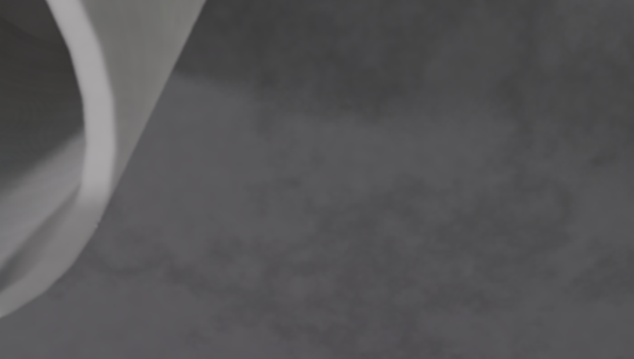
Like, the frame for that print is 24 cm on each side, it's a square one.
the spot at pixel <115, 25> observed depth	7.4 cm
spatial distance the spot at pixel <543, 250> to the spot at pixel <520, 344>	3.6 cm
